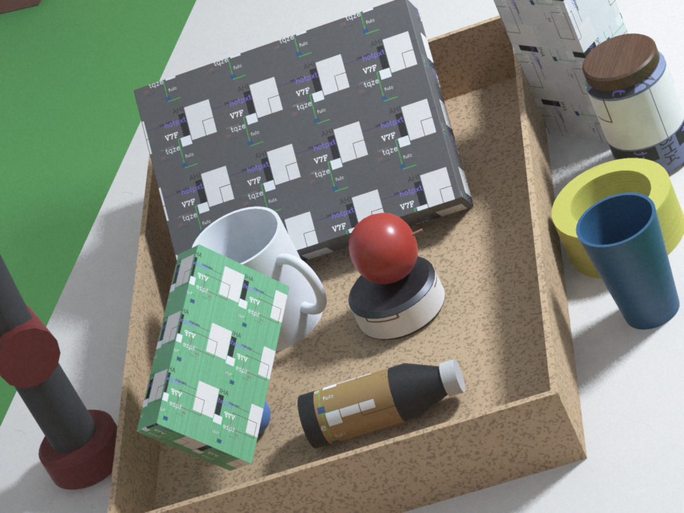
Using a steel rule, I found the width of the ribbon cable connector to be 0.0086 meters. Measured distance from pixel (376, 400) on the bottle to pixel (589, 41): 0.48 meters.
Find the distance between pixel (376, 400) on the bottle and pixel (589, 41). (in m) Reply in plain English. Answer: The straight-line distance between pixel (376, 400) on the bottle and pixel (589, 41) is 0.48 meters.
